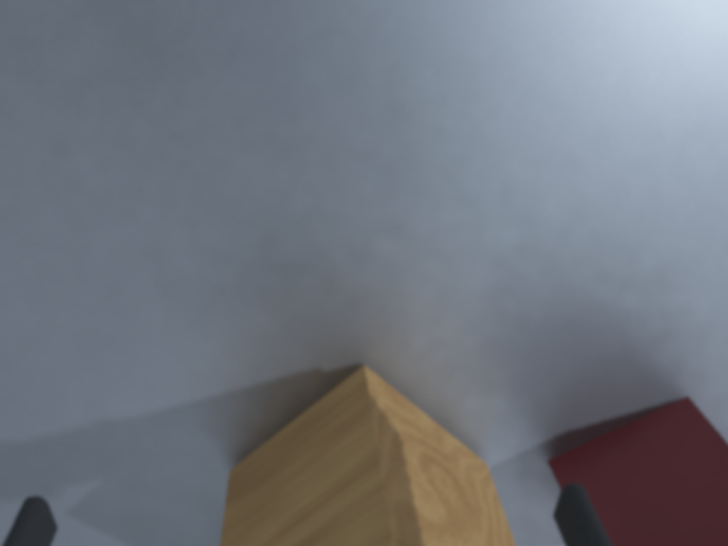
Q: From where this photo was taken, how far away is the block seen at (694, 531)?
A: 0.136 metres
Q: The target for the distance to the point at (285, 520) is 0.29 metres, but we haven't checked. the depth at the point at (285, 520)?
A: 0.128 metres
